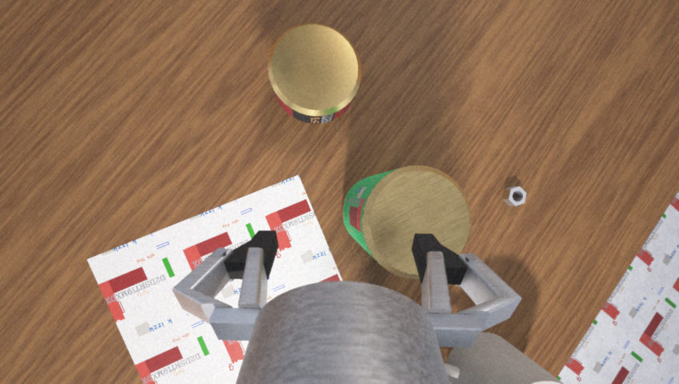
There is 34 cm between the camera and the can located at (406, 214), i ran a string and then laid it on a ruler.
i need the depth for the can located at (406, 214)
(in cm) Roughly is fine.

34 cm.

